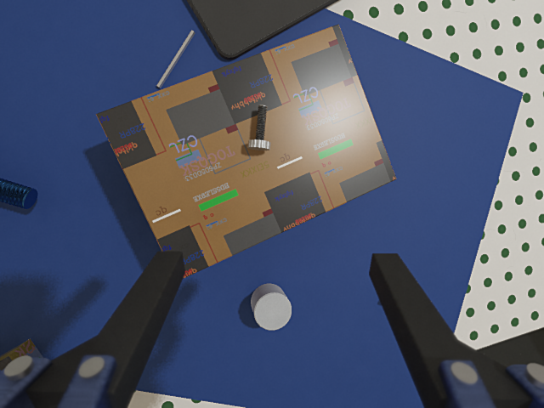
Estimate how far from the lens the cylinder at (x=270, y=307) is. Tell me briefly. Approximately 24.8 centimeters.
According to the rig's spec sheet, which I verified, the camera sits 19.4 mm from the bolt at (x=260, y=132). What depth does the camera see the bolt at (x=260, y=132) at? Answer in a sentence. About 19.4 centimeters, going by the photo. Is 19.4 mm a typo?
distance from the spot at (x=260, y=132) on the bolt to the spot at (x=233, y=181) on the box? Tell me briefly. 3.6 centimeters
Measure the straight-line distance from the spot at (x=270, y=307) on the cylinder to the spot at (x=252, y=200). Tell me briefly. About 9.7 centimeters apart.
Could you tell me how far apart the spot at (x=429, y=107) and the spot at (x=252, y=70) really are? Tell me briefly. About 18.7 centimeters.
